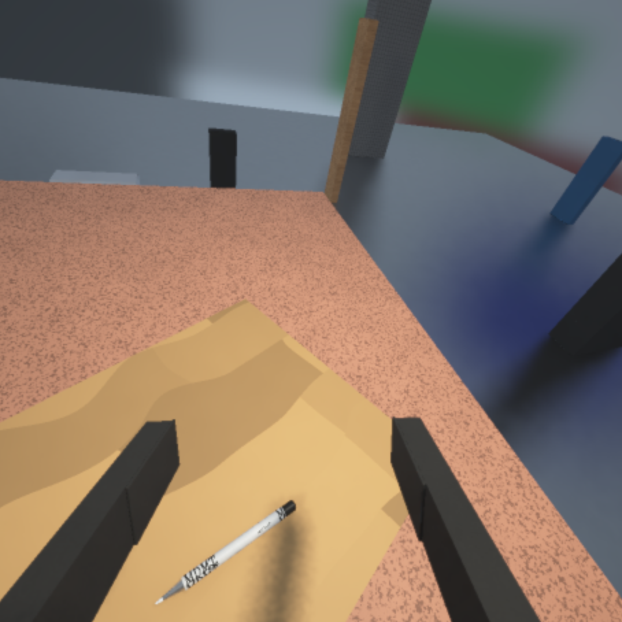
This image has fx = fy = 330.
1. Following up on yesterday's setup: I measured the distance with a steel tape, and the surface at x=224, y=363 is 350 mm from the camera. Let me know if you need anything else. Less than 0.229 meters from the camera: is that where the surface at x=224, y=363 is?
No.
